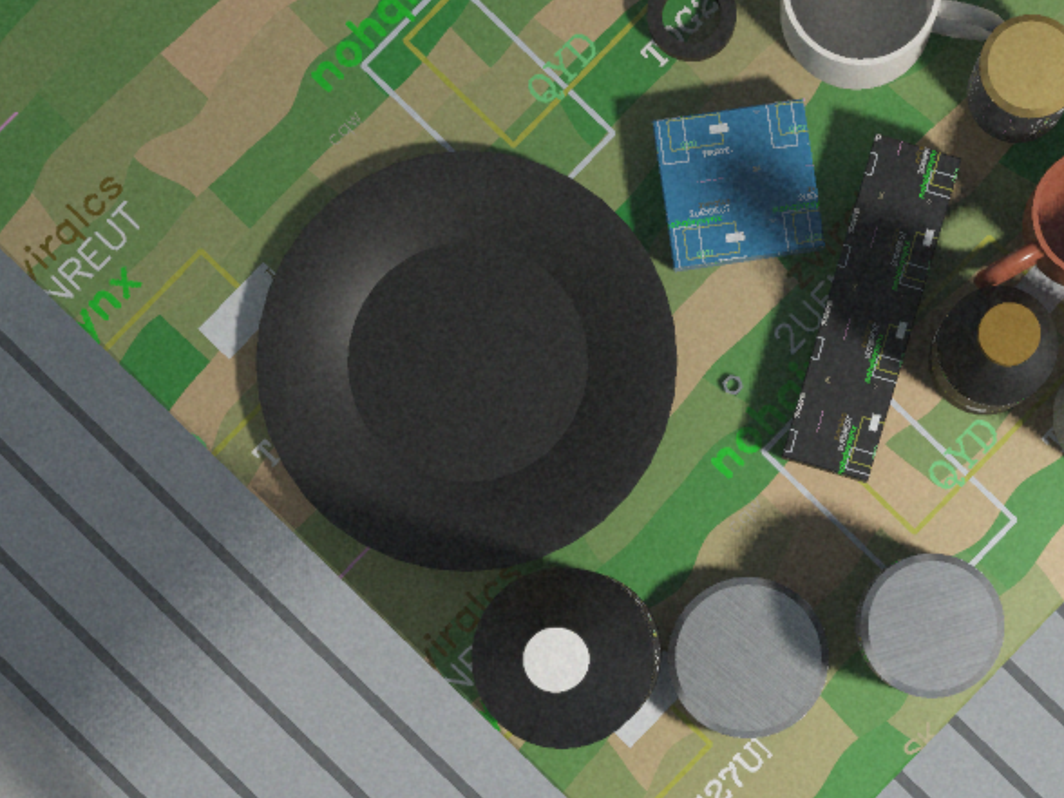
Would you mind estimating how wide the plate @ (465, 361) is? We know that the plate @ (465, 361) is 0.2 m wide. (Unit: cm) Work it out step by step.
Actual span = 20.0 cm (as stated)
No estimate is needed, so the answer is 20.0 cm.
